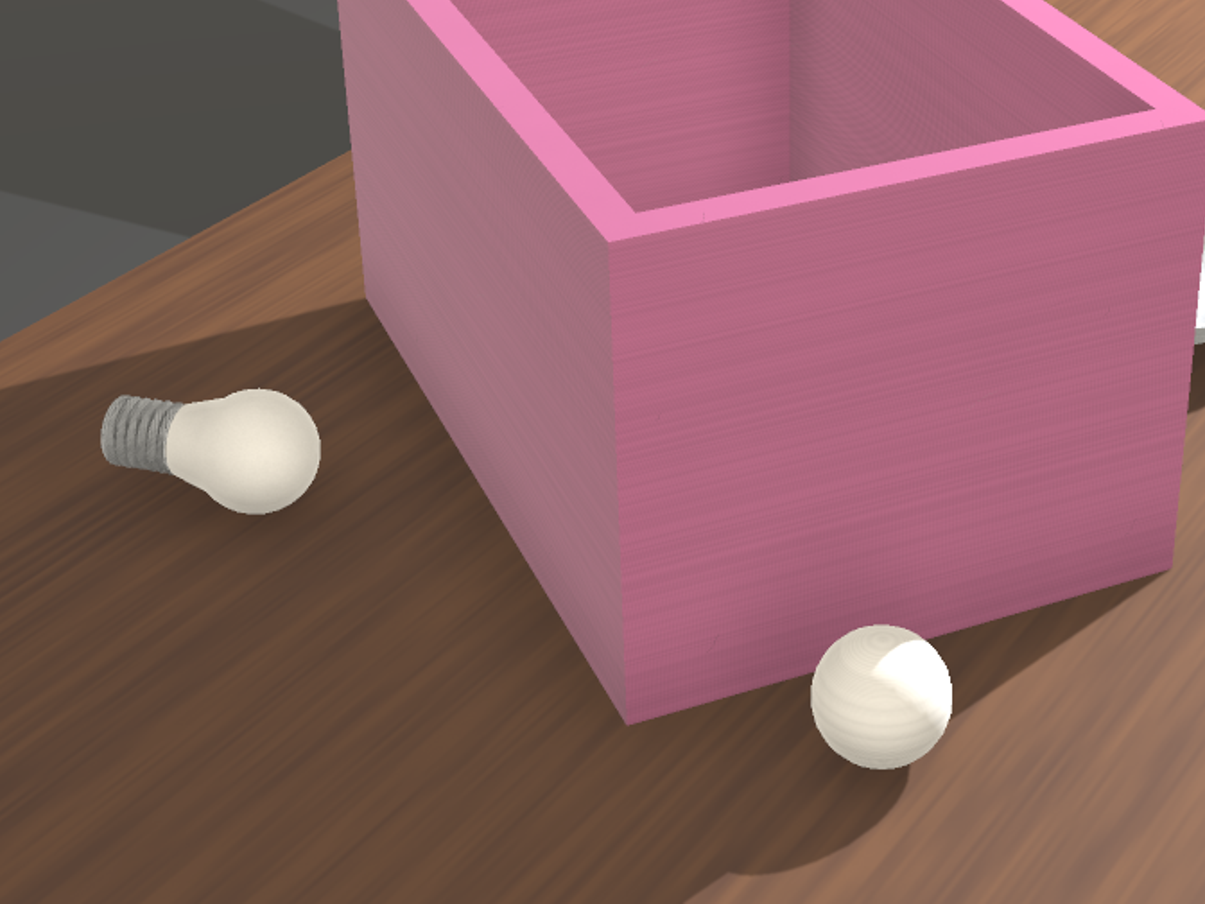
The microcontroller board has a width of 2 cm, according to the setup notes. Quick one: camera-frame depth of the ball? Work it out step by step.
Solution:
True size ≈ 4.2 cm
Opposite edges: (811, 696), (951, 696)
Size in the image = 951 - 811 = 140 px
Focal length ≈ 2330 px
Distance = focal length × true size / size in the image = 2330 × 4.2 / 140 = 69.9 cm
